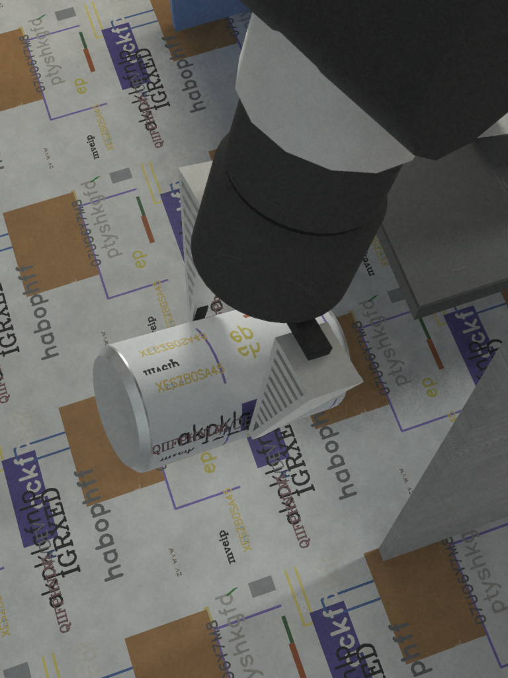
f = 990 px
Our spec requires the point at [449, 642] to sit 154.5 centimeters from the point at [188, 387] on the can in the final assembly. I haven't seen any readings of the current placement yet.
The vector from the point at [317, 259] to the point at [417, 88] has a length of 12 centimeters.
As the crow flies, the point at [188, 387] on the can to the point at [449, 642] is 111 centimeters.
